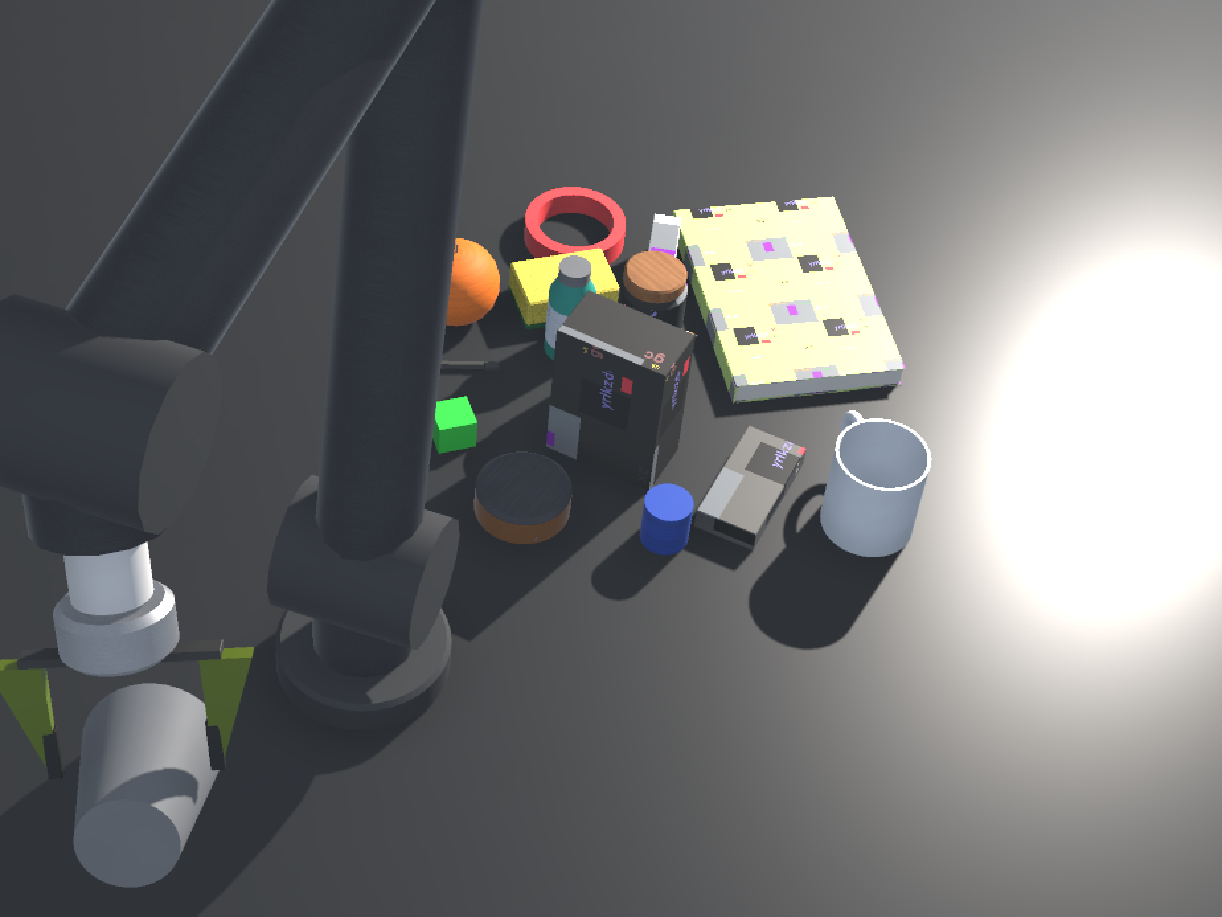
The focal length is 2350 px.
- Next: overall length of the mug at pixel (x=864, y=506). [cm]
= 12
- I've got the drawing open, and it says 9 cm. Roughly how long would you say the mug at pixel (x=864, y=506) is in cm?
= 9
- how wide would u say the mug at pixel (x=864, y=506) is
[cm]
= 6
